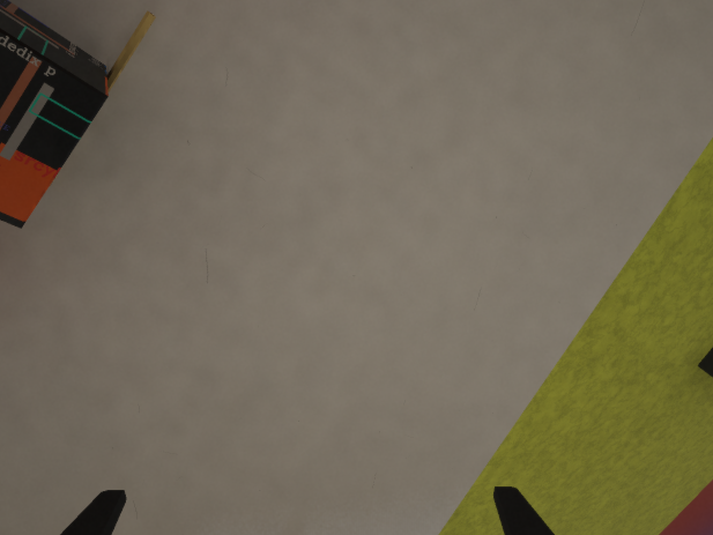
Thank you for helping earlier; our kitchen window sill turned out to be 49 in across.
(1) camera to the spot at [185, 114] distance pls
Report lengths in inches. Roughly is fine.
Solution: 8 in or so.
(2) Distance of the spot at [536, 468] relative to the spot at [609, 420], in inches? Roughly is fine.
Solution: About 16 in, straight-line.
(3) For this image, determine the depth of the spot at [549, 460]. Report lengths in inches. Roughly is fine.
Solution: About 94 in from the camera.
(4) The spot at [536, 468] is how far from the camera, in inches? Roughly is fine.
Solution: Roughly 93 in.
